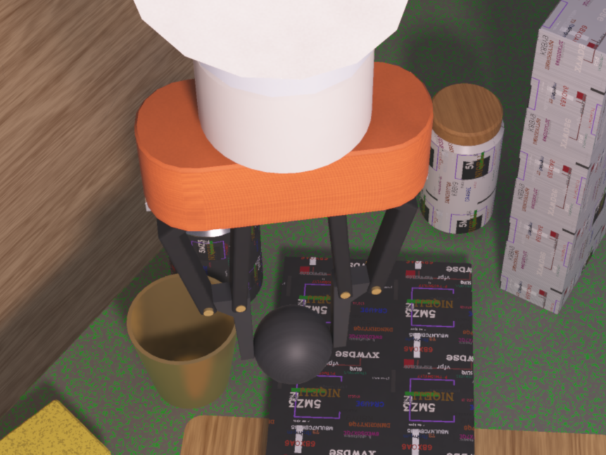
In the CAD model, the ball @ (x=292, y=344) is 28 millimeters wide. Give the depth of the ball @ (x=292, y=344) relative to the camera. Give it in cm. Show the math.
Real span = 2.8 cm (as stated)
Endpoints: (253, 344), (331, 344)
Span in the image = 331 - 253 = 78 px
Focal length: about 1360 px
Distance = focal length * real span / span in the image = 1360 * 2.8 / 78 = 48.8 cm
